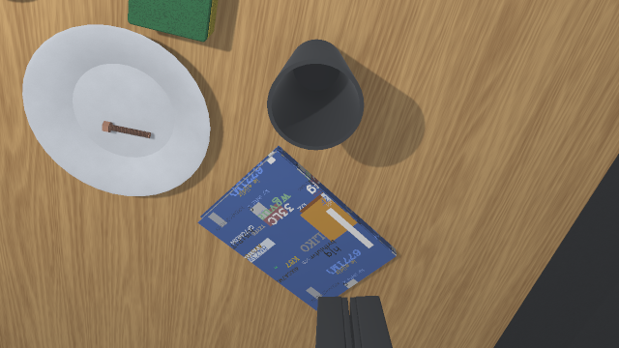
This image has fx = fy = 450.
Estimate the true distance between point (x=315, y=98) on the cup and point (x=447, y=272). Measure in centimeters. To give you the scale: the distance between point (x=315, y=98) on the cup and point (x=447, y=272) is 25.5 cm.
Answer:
It comes to 25.5 cm.
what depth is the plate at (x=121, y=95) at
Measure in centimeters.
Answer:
Depth: 39.8 cm.
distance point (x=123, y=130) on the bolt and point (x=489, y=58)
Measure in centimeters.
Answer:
Straight line: 32.6 cm.
